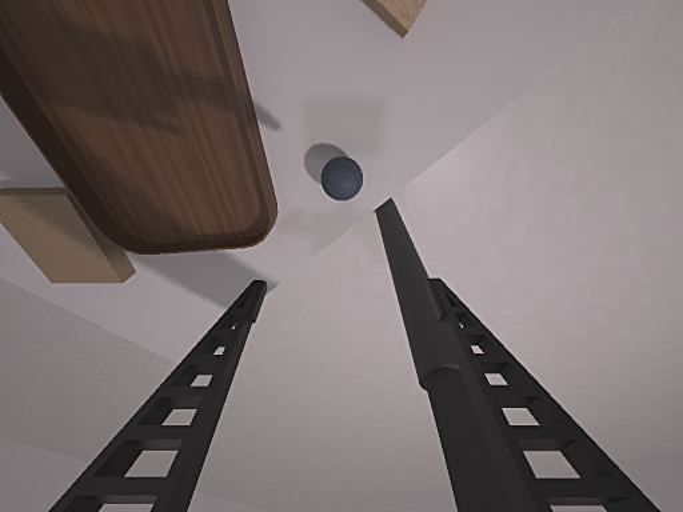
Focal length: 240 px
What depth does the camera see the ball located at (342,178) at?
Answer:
Measured from the camera, the ball located at (342,178) is 20.8 cm away.
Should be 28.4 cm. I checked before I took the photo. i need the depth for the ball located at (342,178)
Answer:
The ball located at (342,178) is at a depth of 28.4 cm.
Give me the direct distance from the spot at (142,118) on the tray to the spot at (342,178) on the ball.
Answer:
In the real scene, the spot at (142,118) on the tray and the spot at (342,178) on the ball are separated by 25.7 cm, point to point.
